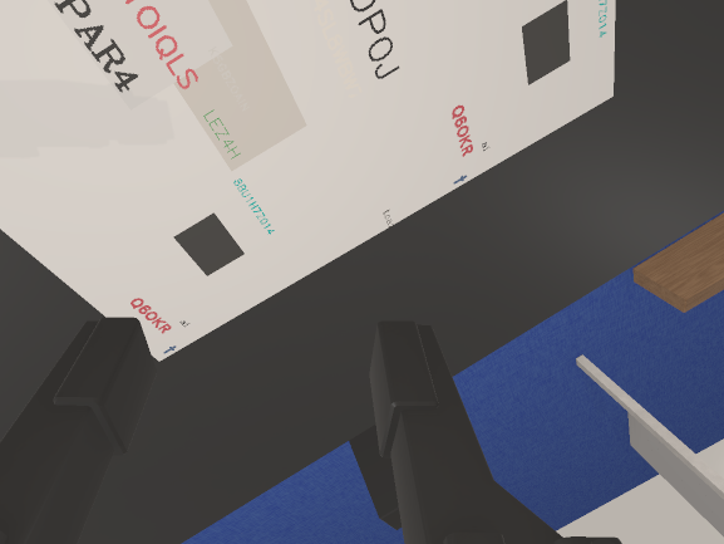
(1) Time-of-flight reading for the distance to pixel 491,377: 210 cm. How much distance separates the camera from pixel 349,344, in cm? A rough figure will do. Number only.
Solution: 29
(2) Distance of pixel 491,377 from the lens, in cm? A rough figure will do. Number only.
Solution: 210
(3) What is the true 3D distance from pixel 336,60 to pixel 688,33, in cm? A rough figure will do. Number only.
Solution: 20
